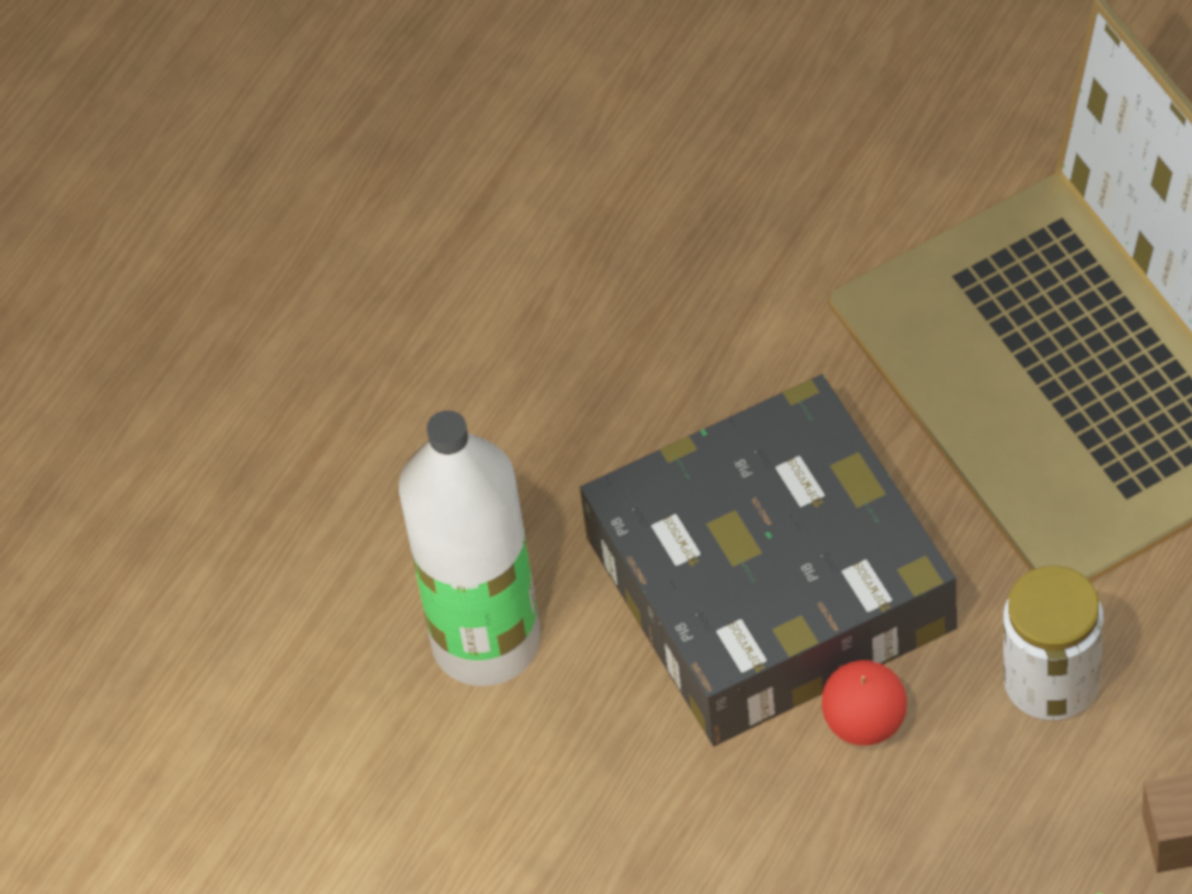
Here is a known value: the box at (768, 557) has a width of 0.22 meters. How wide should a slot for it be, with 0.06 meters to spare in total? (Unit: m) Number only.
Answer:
0.28
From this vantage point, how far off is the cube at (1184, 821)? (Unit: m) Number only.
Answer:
3.38
